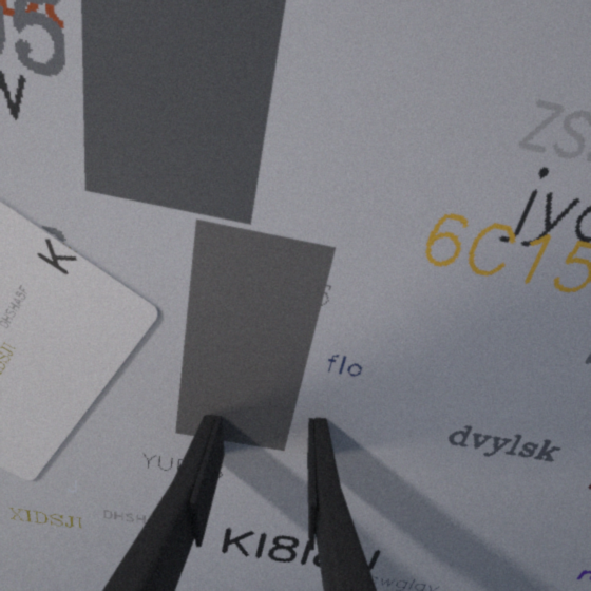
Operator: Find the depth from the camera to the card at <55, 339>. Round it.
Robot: Estimated at 0.1 m.
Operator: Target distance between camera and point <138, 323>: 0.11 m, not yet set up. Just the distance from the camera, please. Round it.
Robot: Looks like 0.1 m.
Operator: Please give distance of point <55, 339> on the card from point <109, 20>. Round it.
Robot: It comes to 0.08 m.
